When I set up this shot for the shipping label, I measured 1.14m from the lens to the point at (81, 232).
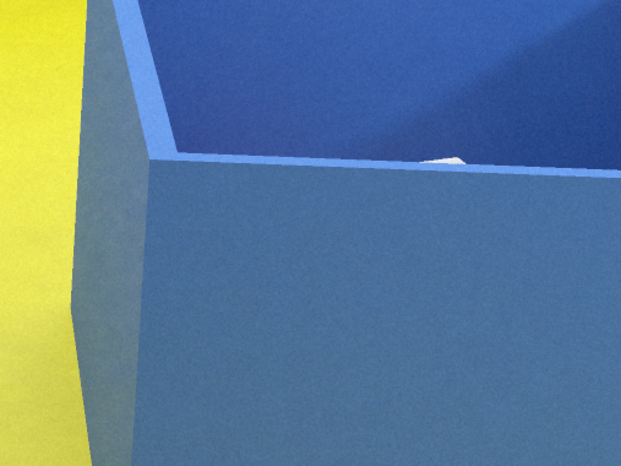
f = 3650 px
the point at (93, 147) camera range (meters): 1.09
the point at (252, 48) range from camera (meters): 1.16
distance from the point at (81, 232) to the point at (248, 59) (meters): 0.08
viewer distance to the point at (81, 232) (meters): 1.14
